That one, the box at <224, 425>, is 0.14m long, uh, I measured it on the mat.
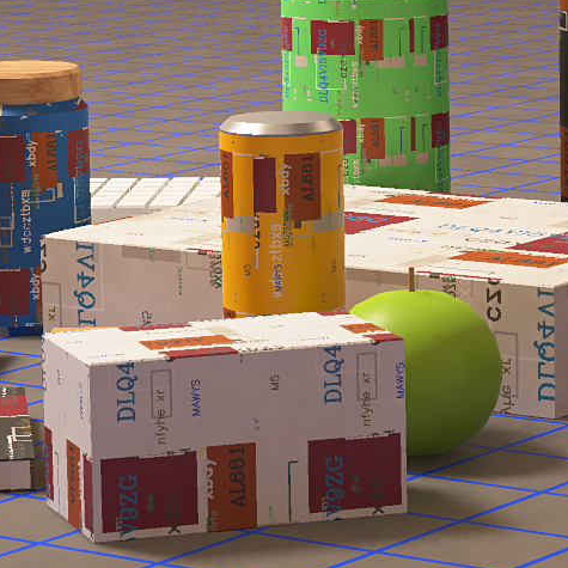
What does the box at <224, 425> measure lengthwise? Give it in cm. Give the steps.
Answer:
Actual size ~ 14.0 cm (as stated)
There's nothing to calculate: the length is 14.0 cm.
